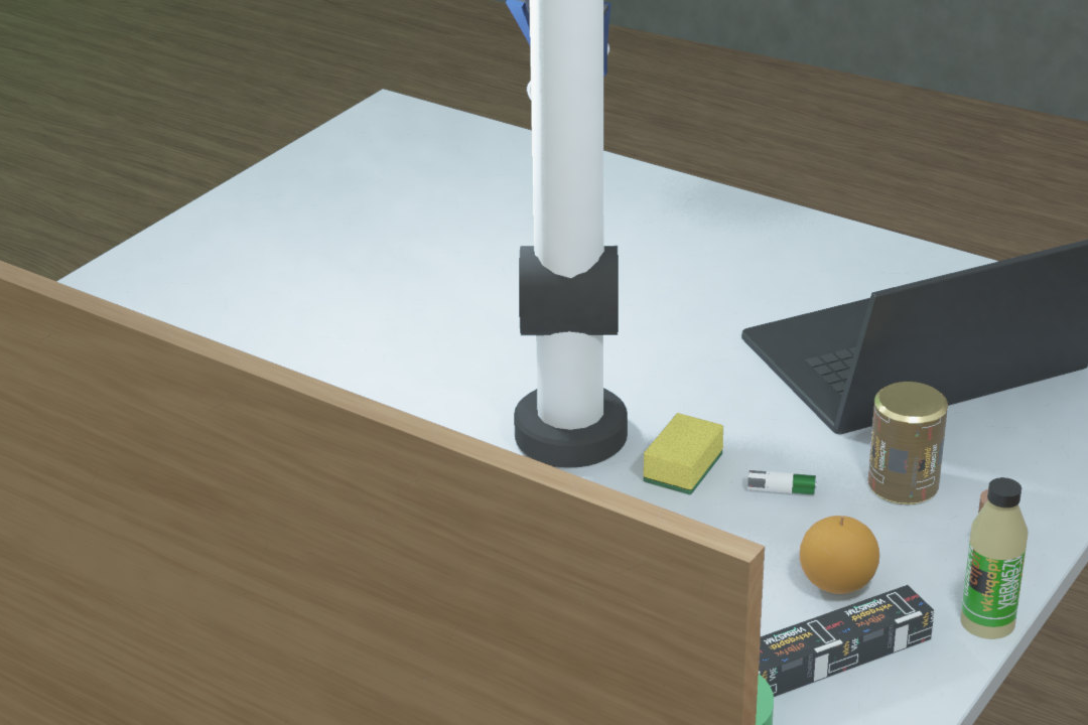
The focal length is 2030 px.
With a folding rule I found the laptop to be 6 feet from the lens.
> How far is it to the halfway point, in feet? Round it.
3 feet
